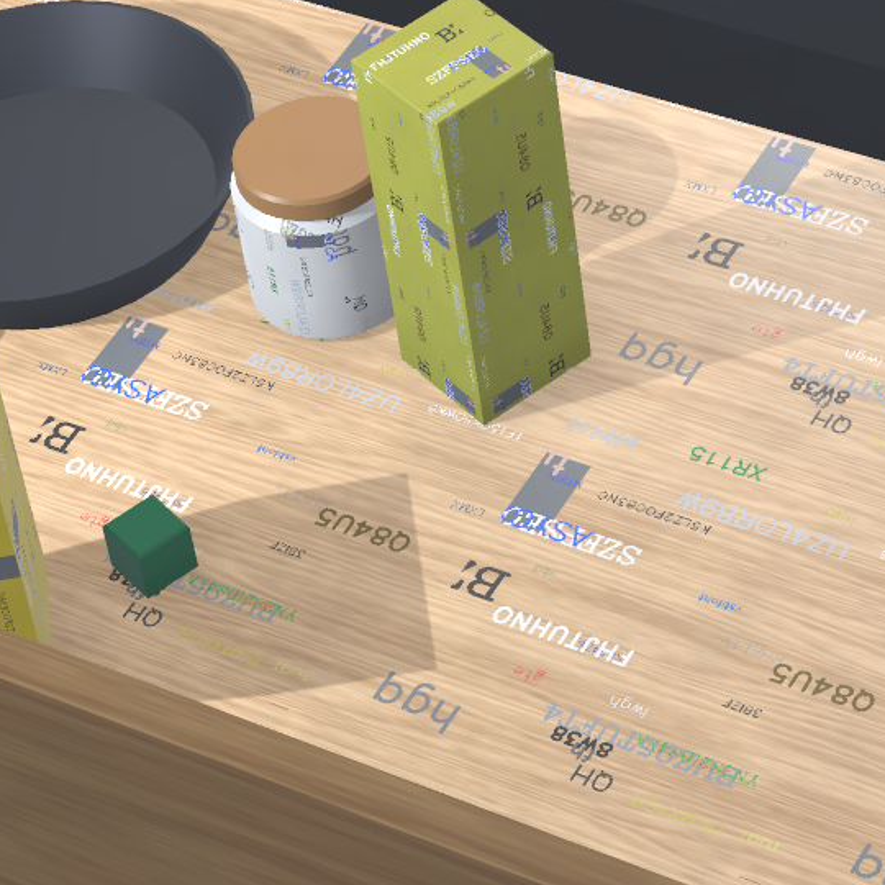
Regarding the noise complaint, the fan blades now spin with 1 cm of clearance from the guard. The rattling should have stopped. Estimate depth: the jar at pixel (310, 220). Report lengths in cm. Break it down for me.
Actual size ≈ 7.2 cm
Edges: (239, 231), (375, 208)
Size in pixels = sqrt((375 - 239)^2 + (231 - 208)^2) = 138 px
Focal length ≈ 4400 px
Distance from the camera = focal length * actual size / size in pixels = 4400 * 7.2 / 138 = 229.6 cm
